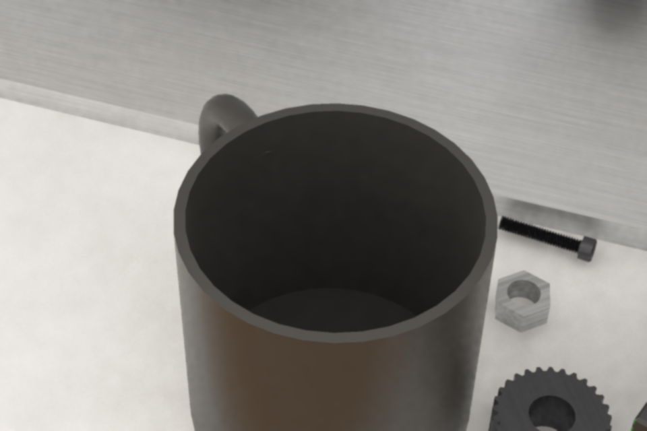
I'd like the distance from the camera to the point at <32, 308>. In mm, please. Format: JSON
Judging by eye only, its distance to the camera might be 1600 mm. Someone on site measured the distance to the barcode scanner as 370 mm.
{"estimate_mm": 445}
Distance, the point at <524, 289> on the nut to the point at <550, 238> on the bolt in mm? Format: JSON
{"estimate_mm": 23}
